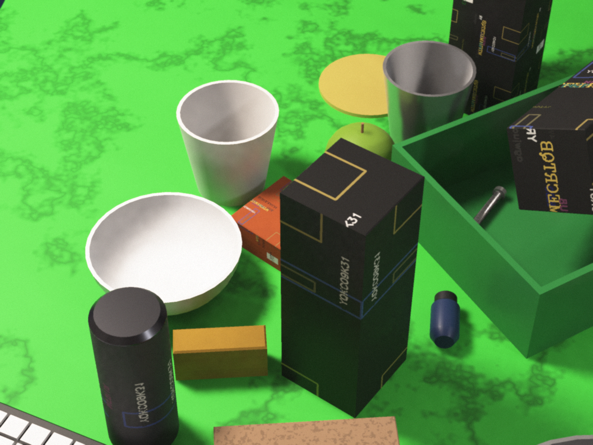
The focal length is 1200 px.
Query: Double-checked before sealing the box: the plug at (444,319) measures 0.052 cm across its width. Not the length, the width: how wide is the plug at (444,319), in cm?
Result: 0.052 cm can't be right. It looks like about 2.3 cm.
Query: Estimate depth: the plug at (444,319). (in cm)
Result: It's roughly 94.7 cm from the lens.
